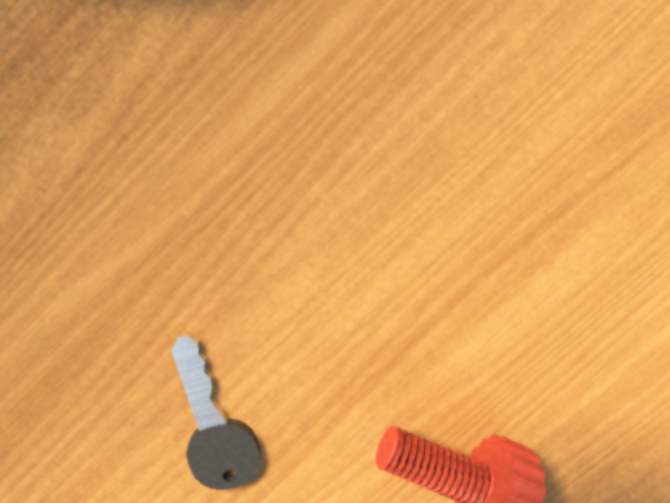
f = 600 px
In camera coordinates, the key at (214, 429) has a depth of 16cm.
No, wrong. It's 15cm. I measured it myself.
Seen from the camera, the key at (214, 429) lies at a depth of 15cm.
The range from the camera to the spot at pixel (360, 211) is 14cm.
